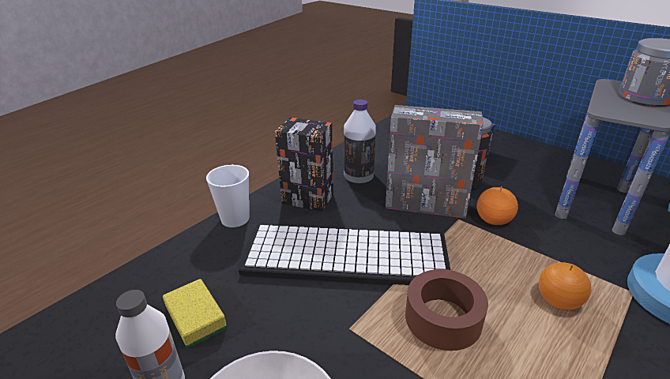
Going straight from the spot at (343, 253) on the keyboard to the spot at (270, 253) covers 0.129 m.
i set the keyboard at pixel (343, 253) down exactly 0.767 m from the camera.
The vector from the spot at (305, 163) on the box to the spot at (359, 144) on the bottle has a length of 0.149 m.
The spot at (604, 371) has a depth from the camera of 0.589 m.
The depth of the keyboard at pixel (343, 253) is 0.767 m.
